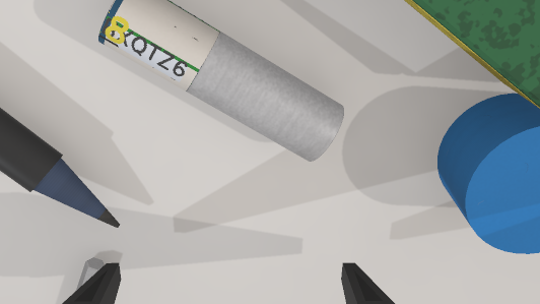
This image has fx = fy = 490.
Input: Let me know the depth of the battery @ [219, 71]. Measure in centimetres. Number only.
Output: 12.2
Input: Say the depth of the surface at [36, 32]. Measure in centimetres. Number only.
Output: 13.5
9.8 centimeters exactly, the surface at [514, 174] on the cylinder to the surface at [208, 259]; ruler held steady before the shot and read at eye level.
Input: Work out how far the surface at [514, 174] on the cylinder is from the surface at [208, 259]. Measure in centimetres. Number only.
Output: 9.8
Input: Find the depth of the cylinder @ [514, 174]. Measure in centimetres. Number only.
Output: 13
